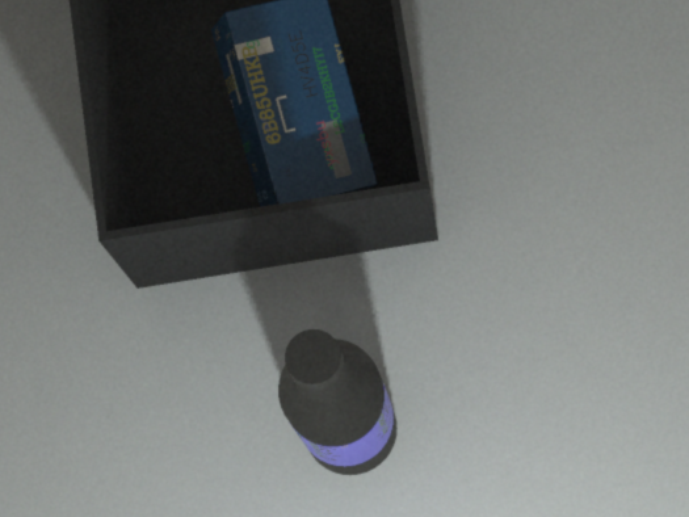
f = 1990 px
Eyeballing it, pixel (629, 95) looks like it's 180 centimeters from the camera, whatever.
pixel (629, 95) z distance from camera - 132 centimeters
